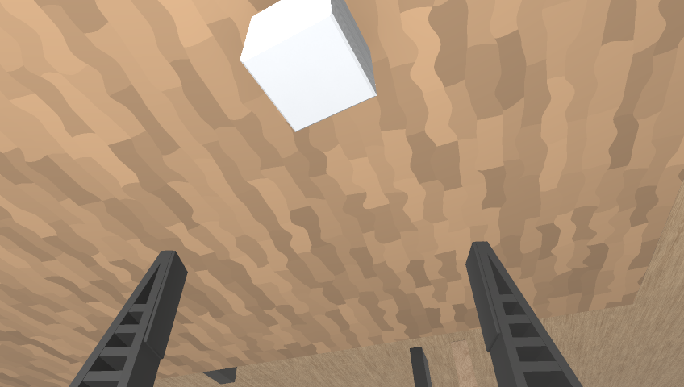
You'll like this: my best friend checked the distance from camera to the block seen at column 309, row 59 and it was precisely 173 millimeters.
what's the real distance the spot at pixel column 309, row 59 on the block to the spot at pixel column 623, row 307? Around 2373 millimeters
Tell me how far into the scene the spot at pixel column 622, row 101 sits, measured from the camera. Around 245 millimeters
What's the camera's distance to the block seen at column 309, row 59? 173 millimeters
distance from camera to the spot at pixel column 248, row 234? Around 327 millimeters
